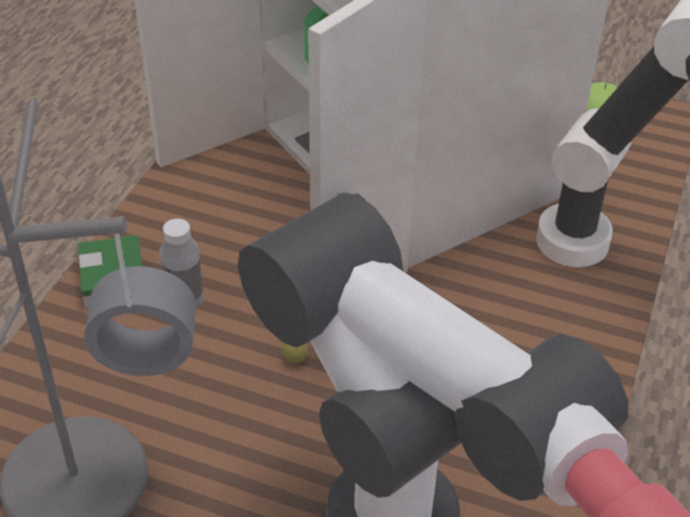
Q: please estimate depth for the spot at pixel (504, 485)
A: 951mm
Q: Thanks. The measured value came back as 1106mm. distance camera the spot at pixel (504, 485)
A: 1106mm
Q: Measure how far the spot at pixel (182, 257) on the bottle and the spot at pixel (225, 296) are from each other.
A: 117mm
